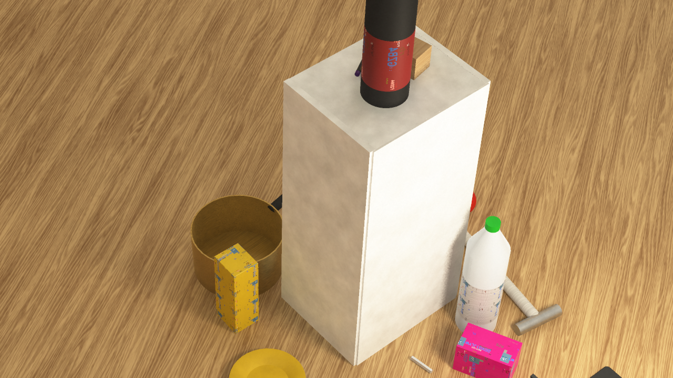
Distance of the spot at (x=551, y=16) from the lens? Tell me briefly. Estimated at 3.59 metres.
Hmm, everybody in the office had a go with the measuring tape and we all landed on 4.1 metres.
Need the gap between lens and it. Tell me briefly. You said it's 4.1 metres.
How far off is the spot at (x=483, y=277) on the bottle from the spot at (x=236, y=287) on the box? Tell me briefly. Straight line: 0.56 metres.
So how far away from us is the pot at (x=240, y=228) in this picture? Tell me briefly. The camera is 3.45 metres from the pot at (x=240, y=228).
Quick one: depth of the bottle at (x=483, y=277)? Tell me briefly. Depth: 3.1 metres.
